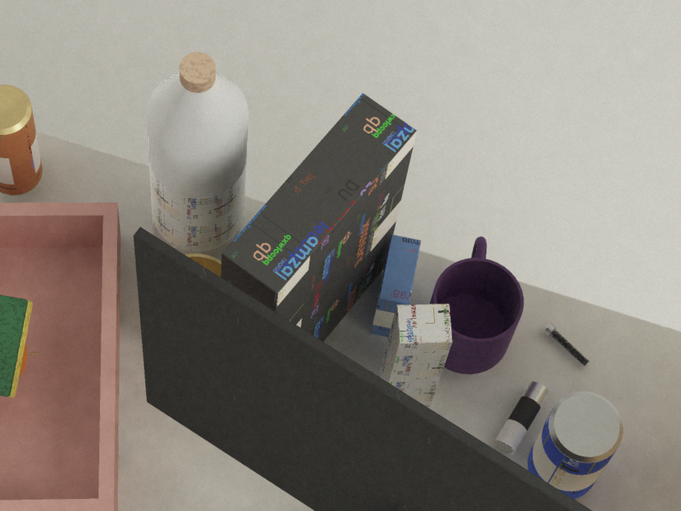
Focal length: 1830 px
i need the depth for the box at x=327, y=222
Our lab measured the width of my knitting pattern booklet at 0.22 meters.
1.49 meters

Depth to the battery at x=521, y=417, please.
1.71 meters

